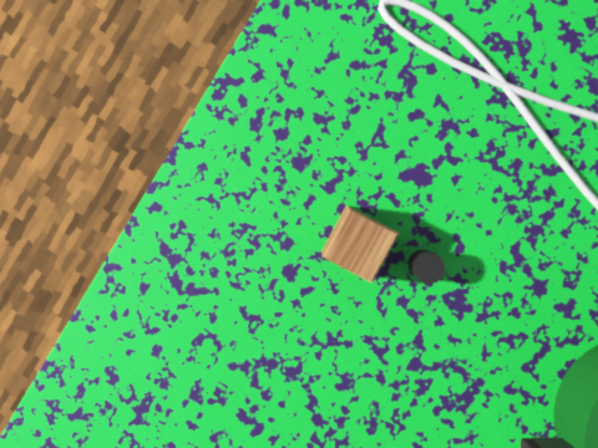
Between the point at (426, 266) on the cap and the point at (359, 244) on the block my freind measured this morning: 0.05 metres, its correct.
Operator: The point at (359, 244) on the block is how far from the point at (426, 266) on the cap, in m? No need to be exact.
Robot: The stated value is 0.05 metres.
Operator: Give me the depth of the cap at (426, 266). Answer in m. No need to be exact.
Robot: It's 0.41 metres away.
